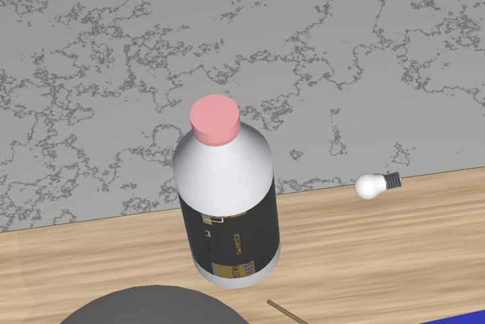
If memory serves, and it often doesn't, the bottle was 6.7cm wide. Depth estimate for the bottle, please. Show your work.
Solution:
True size ≈ 6.2 cm
Edges: (179, 200), (273, 181)
Apparent size = √((273 - 179)² + (200 - 181)²) = 96 px
Focal length ≈ 1170 px
Depth = focal length × true size / apparent size = 1170 × 6.2 / 96 = 75.6 cm
